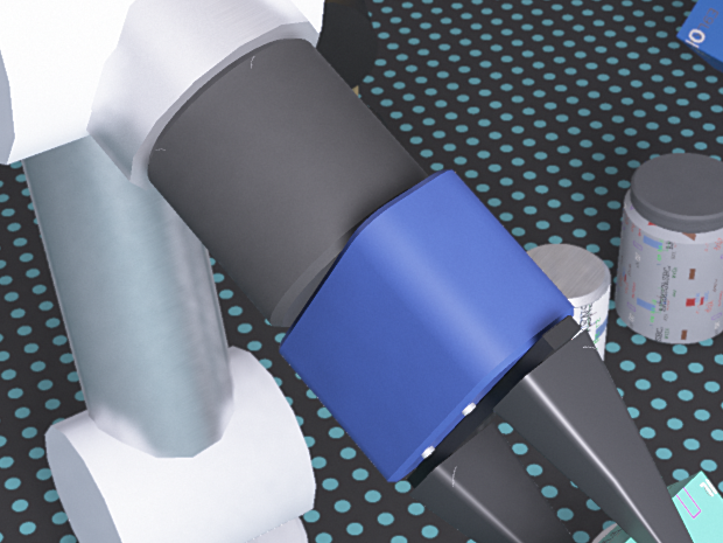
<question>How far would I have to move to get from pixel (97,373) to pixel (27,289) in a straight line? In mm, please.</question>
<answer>397</answer>
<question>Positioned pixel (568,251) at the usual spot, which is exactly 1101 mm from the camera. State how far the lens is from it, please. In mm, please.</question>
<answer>1101</answer>
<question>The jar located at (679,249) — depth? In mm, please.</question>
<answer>1150</answer>
